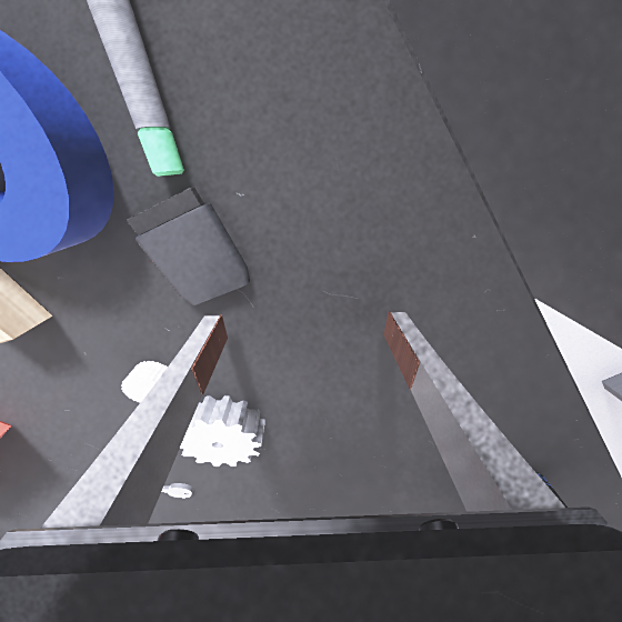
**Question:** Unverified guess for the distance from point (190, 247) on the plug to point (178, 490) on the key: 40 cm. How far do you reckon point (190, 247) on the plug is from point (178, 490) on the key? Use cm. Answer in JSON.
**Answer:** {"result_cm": 23}

